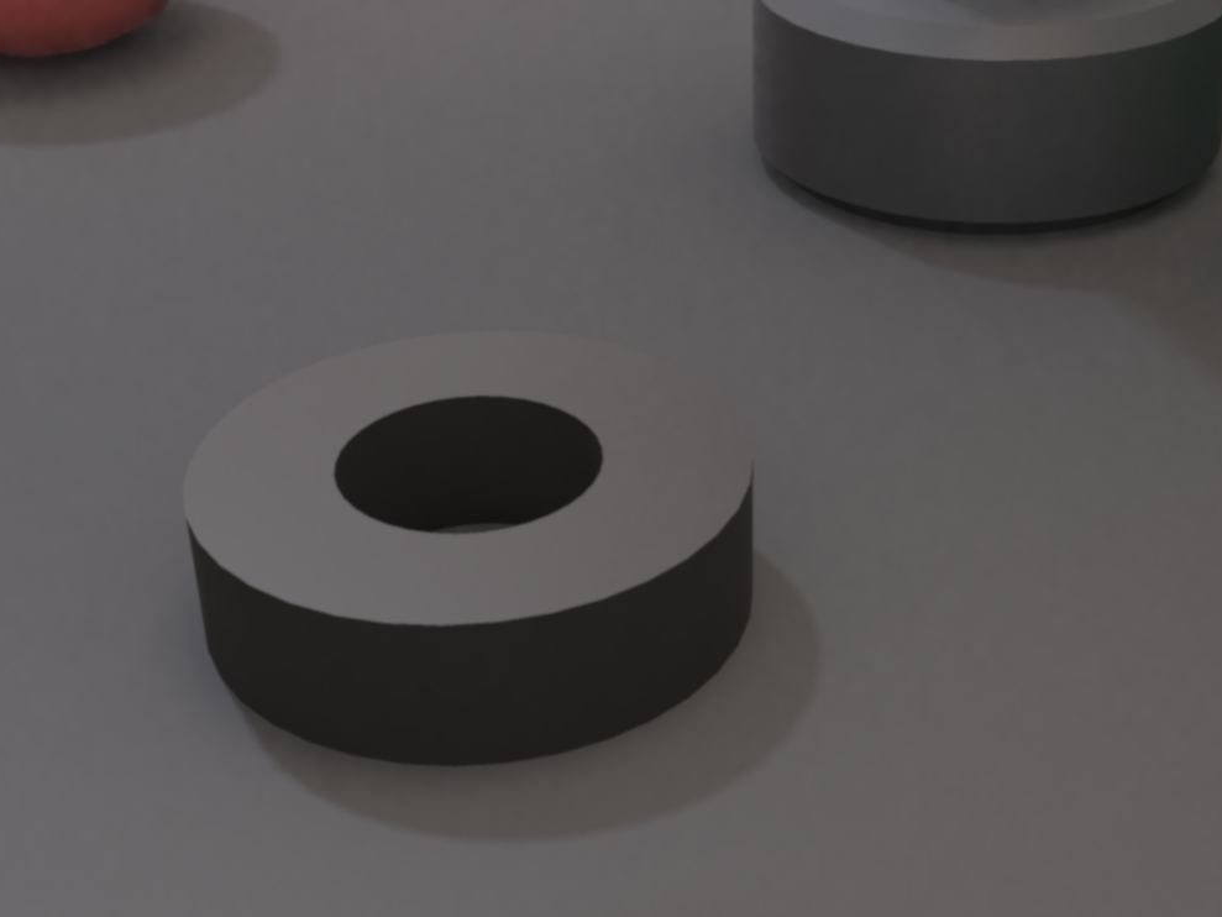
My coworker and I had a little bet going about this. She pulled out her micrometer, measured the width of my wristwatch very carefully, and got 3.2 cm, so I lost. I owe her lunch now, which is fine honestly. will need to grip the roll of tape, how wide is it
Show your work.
Depth ≈ 24.4 cm
Endpoints: (194, 564), (753, 531)
Size in the image = sqrt((753 - 194)^2 + (564 - 531)^2) = 560 px
Focal length ≈ 2140 px
Actual size = depth * size in the image / focal length = 24.4 * 560 / 2140 = 6.4 cm
